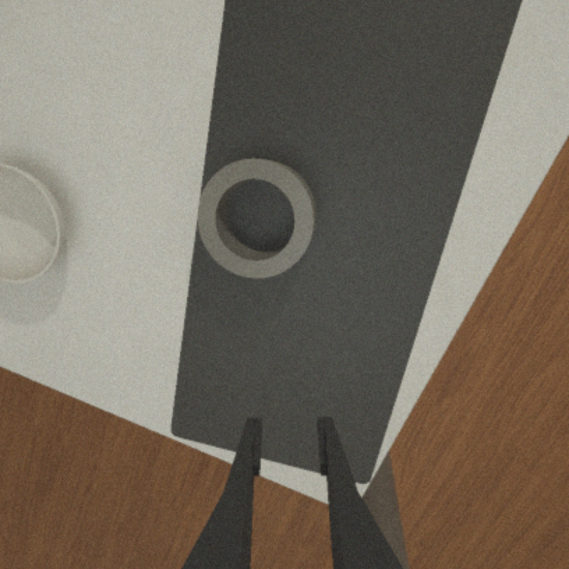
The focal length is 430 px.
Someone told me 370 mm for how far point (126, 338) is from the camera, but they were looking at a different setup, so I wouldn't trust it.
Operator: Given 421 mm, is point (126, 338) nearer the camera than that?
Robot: No.
